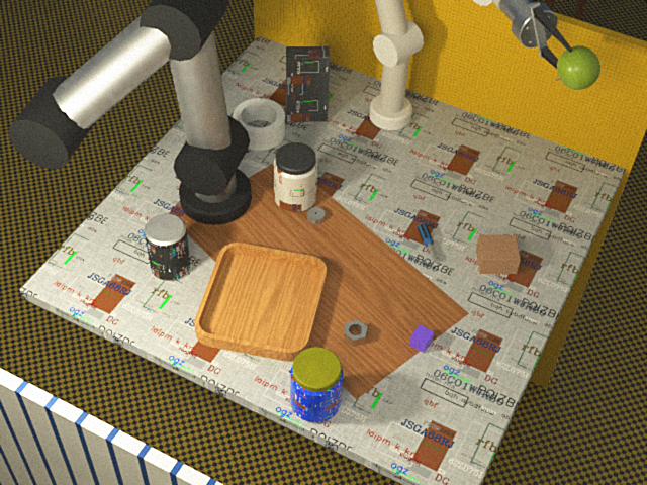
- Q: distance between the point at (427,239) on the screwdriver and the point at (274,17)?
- The vector from the point at (427,239) on the screwdriver to the point at (274,17) has a length of 0.69 meters.
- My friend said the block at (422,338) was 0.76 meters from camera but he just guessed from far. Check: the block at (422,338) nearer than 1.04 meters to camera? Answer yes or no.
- No.
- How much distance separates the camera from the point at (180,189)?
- The distance from the camera to the point at (180,189) is 1.88 meters.
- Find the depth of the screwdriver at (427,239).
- The camera sees the screwdriver at (427,239) at a depth of 1.83 meters.
